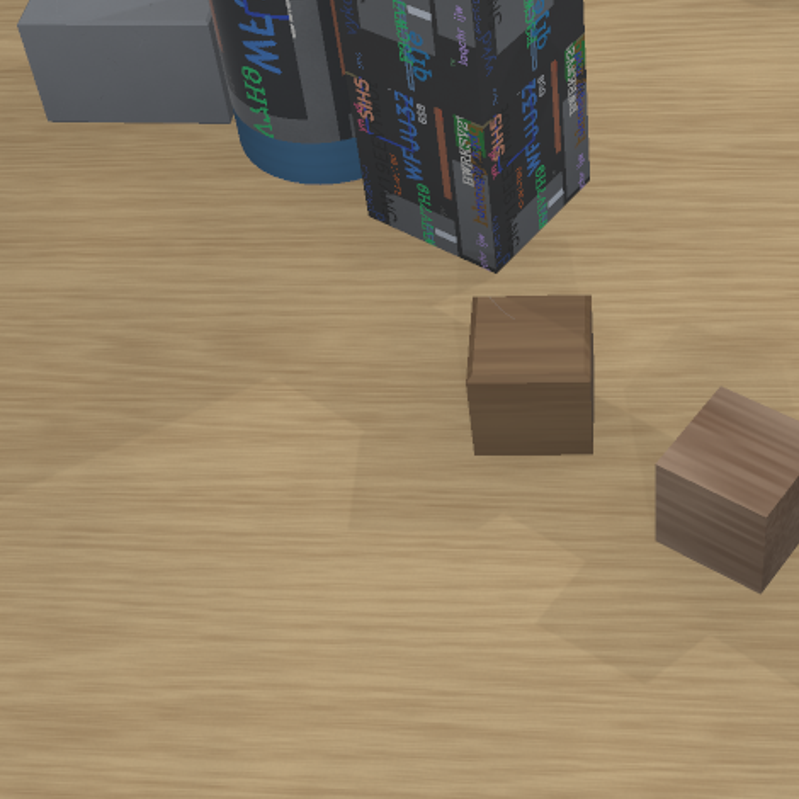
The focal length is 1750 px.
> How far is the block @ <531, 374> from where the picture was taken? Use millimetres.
About 397 millimetres.
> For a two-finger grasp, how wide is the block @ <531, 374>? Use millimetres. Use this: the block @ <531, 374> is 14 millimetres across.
14 millimetres.
